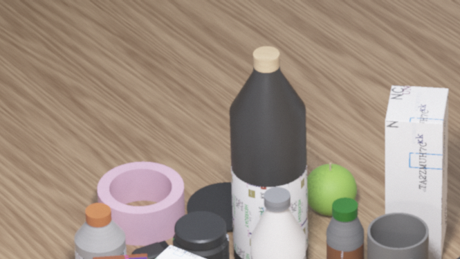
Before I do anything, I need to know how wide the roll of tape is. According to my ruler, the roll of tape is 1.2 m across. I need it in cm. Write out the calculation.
1.2 m can't be right, so I'll go by the picture.
Distance ≈ 436.7 cm
Opposite edges: (105, 203), (184, 203)
Span in pixels = 184 - 105 = 79 px
Focal length ≈ 3640 px
Physical span = distance * span in pixels / focal length = 436.7 * 79 / 3640 = 9.5 cm
